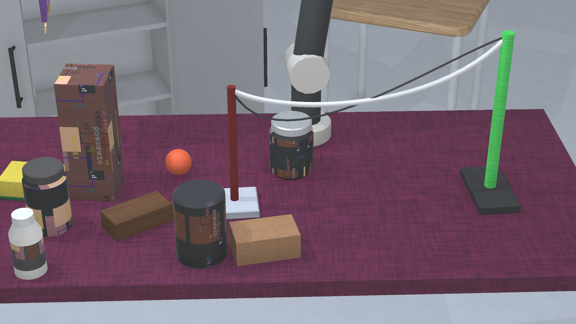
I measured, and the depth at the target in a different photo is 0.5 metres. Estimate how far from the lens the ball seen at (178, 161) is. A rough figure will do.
roughly 1.6 metres
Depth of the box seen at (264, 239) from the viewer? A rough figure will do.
roughly 1.4 metres
